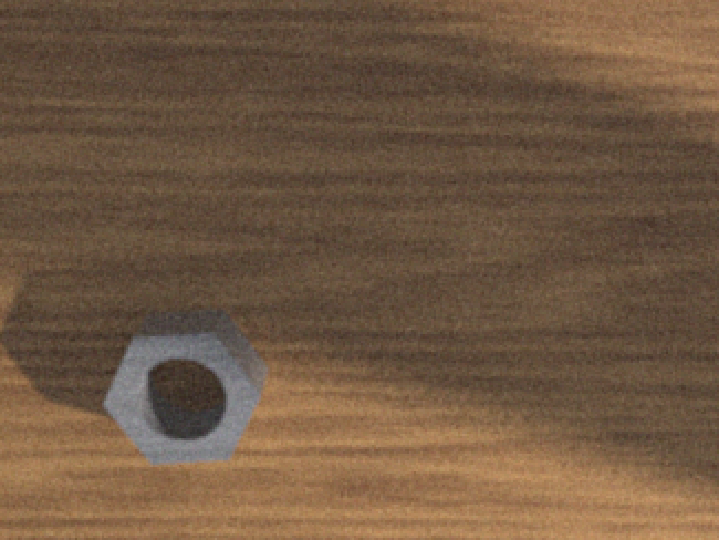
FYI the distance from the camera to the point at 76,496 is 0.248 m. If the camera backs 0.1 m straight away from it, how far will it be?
0.348 m

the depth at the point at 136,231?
0.231 m

